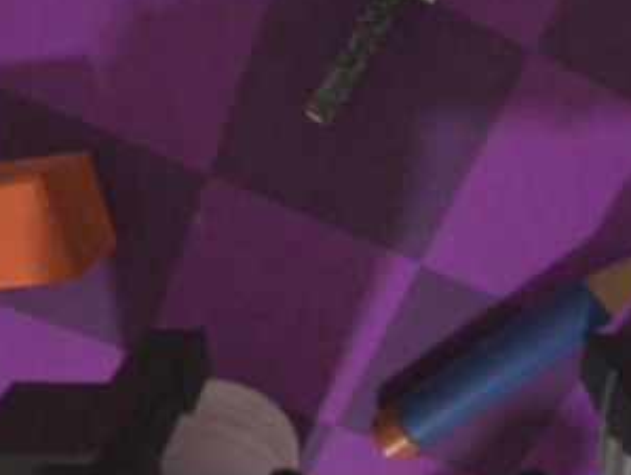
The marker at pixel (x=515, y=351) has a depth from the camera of 12.9cm.
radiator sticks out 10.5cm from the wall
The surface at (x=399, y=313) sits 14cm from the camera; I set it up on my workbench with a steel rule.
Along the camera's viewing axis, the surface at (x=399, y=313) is 14cm out.
